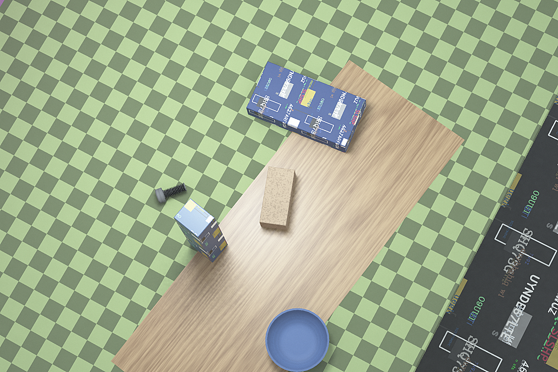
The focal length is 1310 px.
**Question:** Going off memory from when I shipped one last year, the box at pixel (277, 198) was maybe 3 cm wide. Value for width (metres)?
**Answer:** 0.05

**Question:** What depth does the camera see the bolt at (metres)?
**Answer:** 2.19

